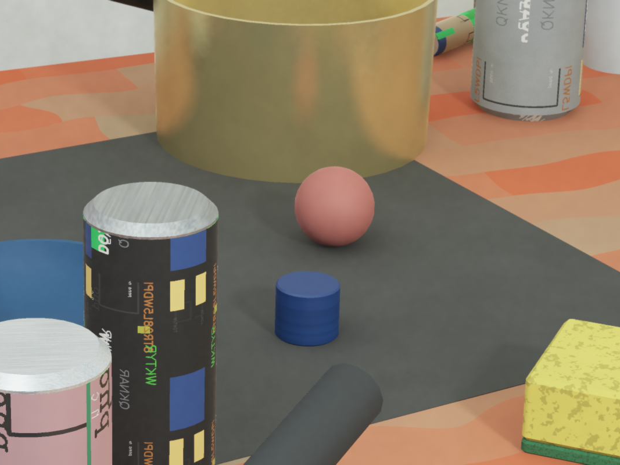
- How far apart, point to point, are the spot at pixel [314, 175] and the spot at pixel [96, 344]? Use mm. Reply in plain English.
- The 3D distance between the spot at pixel [314, 175] and the spot at pixel [96, 344] comes to 436 millimeters.
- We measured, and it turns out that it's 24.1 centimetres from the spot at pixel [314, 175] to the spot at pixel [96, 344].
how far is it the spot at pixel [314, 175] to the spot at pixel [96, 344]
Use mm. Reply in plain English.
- Between the spot at pixel [314, 175] and the spot at pixel [96, 344], the distance is 241 millimeters.
